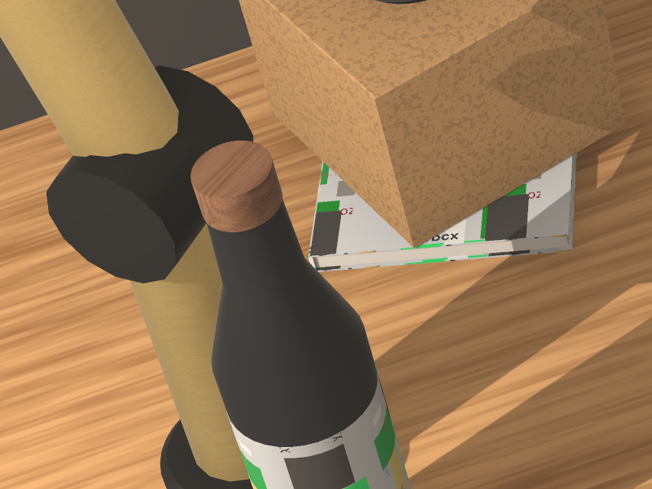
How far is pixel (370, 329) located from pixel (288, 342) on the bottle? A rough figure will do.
9 in.
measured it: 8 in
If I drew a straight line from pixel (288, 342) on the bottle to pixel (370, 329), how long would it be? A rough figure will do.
8 in.
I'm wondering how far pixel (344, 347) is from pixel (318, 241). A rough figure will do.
9 in.
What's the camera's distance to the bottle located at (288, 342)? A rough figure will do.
35 in.
